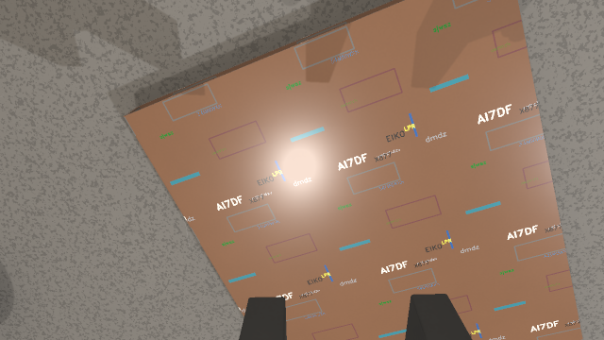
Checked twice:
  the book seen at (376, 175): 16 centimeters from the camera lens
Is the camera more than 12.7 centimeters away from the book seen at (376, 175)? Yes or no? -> Yes.
